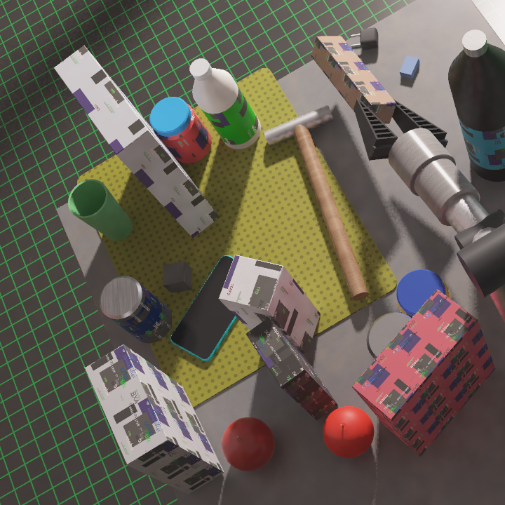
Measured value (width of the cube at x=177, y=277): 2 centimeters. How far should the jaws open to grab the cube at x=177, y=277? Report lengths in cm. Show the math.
Actual size = 2.0 cm (given)
There's nothing to calculate: the width is 2.0 cm.
